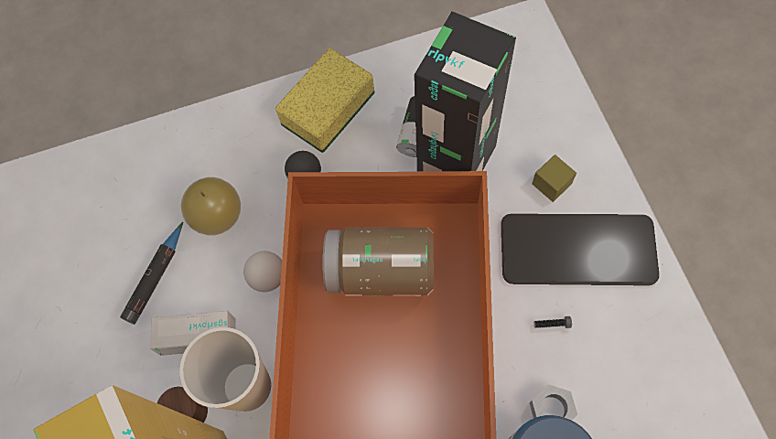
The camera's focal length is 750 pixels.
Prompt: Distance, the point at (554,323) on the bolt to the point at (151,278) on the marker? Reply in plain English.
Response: approx 41.9 cm

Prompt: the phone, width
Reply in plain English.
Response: Maybe 7.7 cm.

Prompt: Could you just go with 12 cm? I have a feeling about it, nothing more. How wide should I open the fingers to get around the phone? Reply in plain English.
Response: I'd say 7.7 cm.

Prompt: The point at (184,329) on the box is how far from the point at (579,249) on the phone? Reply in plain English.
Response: 41.3 cm or so.

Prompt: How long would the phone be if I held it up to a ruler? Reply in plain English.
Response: My estimate is 16 cm.

